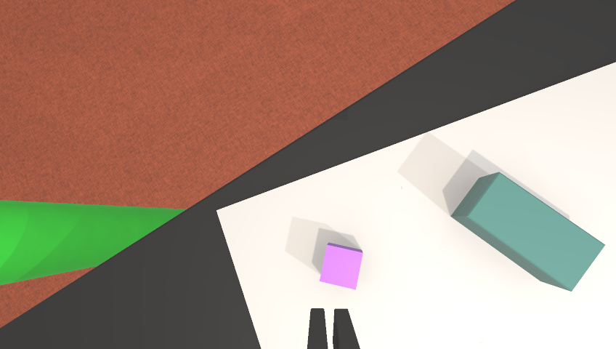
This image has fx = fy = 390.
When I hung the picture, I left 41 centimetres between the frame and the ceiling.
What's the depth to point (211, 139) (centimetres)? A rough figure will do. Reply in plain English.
The distance between the lens and point (211, 139) is 108 centimetres.
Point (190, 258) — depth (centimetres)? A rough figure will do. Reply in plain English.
The distance between the lens and point (190, 258) is 31 centimetres.
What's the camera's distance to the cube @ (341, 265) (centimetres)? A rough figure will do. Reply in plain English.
Seen from the camera, the cube @ (341, 265) lies at a depth of 27 centimetres.
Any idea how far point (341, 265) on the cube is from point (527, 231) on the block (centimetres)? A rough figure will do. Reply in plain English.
The segment joining point (341, 265) on the cube and point (527, 231) on the block has a length of 12 centimetres.
